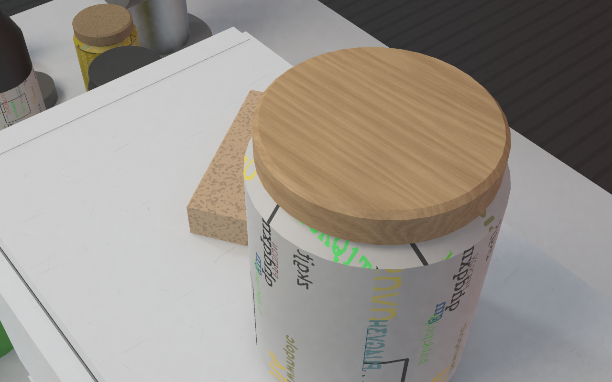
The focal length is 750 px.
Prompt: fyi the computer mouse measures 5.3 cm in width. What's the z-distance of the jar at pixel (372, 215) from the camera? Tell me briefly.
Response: 21 cm.

